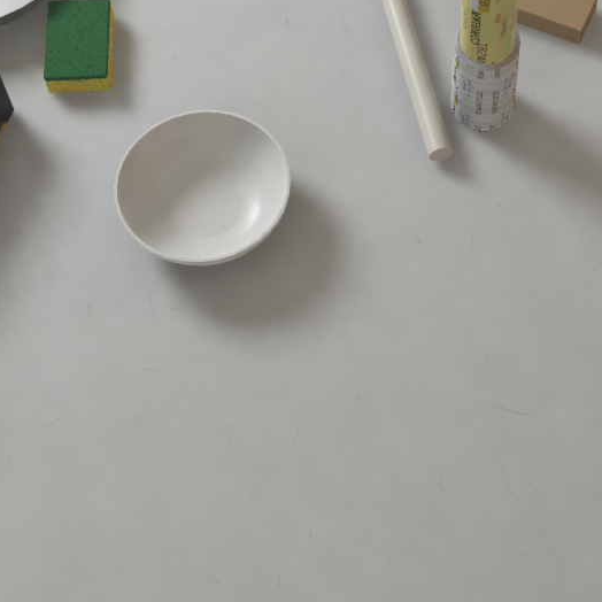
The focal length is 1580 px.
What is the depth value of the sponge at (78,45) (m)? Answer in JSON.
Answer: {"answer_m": 1.65}
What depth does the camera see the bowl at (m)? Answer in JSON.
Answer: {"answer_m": 1.6}
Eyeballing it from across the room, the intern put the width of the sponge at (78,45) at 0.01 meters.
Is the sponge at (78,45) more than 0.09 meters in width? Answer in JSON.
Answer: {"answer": false}
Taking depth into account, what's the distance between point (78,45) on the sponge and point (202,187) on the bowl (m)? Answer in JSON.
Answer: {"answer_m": 0.21}
